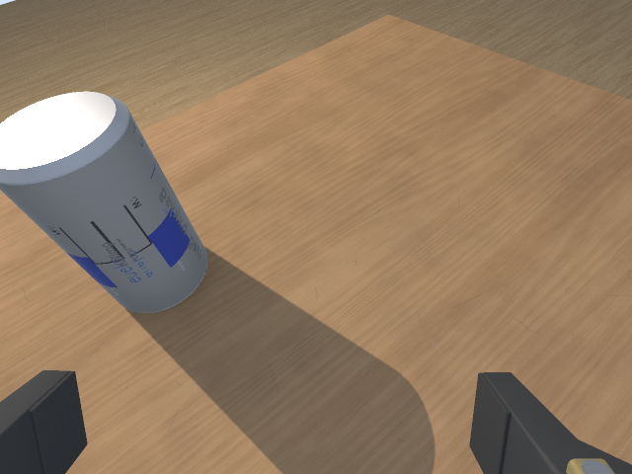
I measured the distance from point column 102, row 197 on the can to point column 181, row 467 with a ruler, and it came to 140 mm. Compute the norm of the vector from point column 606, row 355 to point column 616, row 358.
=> 5 mm
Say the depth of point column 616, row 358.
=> 202 mm
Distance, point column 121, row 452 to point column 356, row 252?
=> 180 mm
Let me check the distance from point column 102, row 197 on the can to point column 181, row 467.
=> 140 mm
